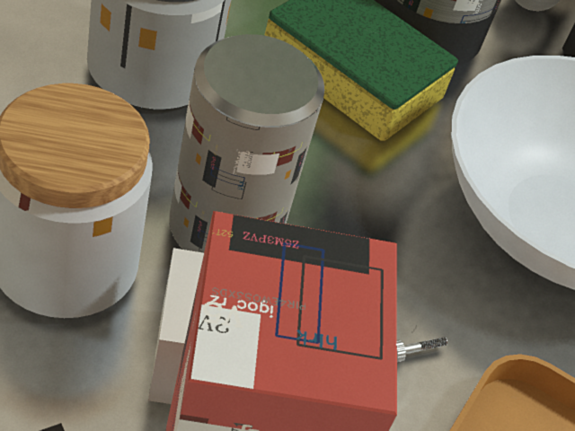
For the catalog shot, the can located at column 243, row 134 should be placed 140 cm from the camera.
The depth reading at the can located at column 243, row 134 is 52.9 cm.
